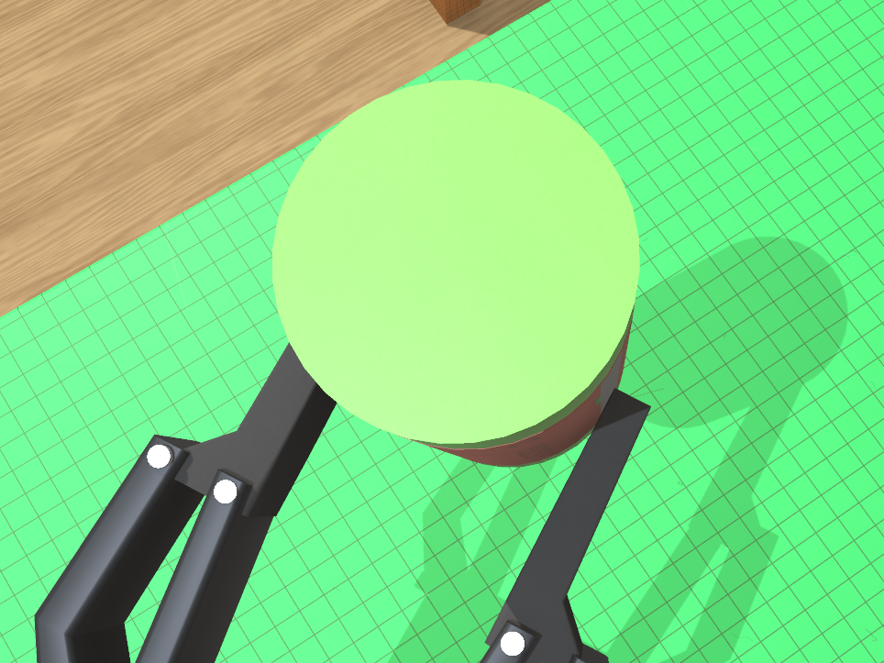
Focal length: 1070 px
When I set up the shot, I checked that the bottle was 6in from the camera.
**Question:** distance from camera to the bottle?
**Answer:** 6in

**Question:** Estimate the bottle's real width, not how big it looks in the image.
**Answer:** 2.1in

